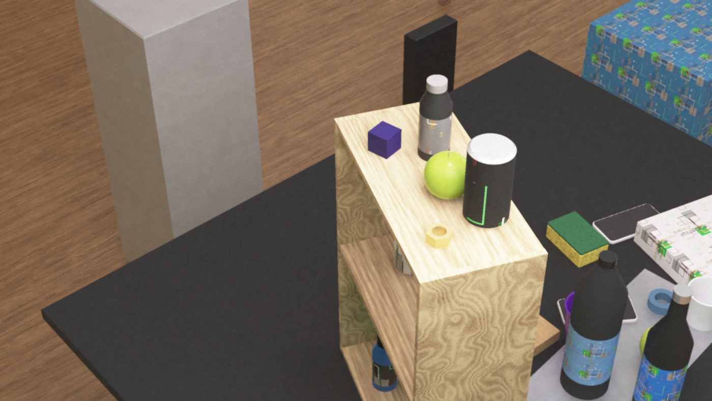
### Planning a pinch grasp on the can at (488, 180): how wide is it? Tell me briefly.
Measured across, the can at (488, 180) comes to 0.06 m.

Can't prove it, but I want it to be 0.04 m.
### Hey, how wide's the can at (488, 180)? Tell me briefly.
The can at (488, 180) measures 0.06 m across.

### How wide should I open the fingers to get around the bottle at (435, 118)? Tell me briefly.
The bottle at (435, 118) measures 0.05 m across.

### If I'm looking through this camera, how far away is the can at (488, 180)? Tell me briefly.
Seen from the camera, the can at (488, 180) lies at a depth of 1.45 m.

